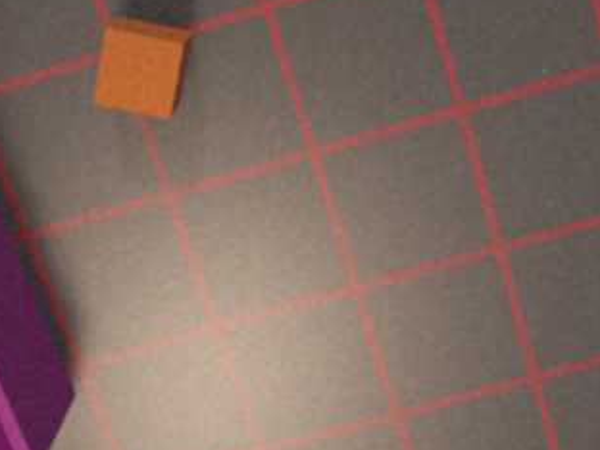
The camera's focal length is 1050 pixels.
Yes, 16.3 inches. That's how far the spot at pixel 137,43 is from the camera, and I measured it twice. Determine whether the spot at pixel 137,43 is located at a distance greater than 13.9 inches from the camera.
yes
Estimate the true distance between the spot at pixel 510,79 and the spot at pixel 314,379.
~6.5 inches
